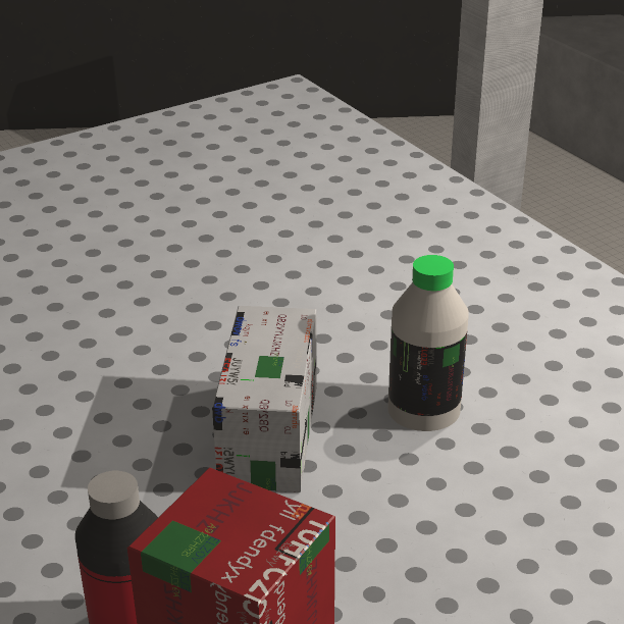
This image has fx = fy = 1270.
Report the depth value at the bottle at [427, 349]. 94.7 cm
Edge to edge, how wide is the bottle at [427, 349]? 5.6 cm
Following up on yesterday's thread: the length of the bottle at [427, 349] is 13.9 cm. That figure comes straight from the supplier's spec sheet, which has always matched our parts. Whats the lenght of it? 13.9 cm
